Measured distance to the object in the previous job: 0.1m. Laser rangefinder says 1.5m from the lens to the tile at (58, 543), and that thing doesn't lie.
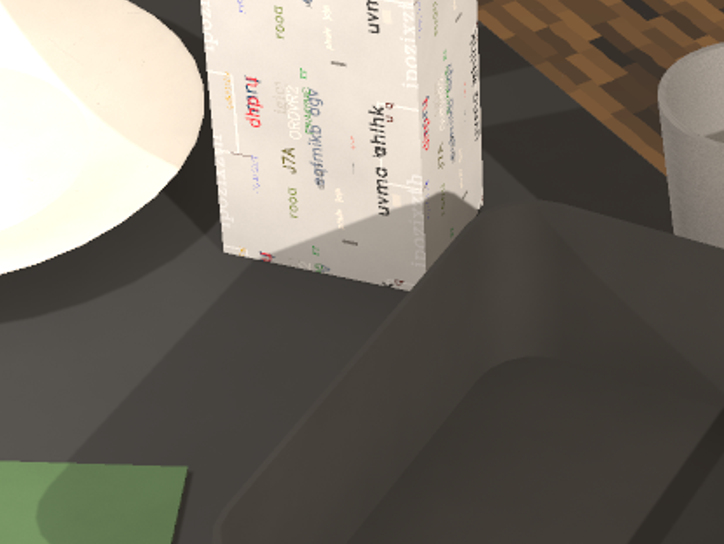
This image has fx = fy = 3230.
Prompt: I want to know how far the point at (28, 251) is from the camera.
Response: 1.6m.

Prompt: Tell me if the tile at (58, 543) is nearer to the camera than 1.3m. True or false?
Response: False.

